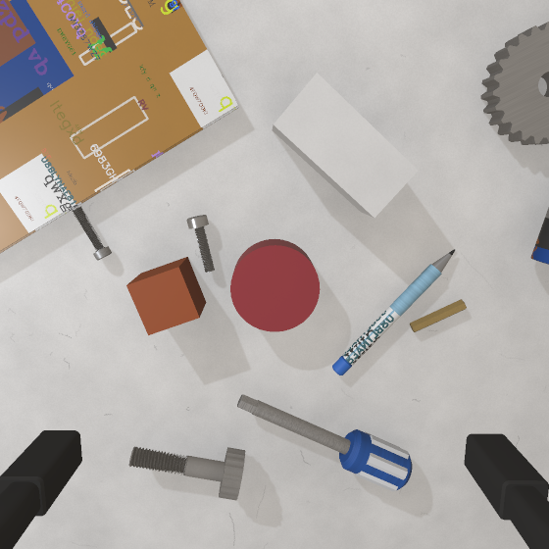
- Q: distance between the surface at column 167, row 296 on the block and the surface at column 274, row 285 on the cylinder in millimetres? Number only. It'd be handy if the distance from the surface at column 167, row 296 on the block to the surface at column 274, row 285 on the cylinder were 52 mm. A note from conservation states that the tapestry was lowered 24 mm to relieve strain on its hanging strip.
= 57
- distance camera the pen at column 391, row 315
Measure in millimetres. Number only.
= 272
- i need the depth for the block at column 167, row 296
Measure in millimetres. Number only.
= 245
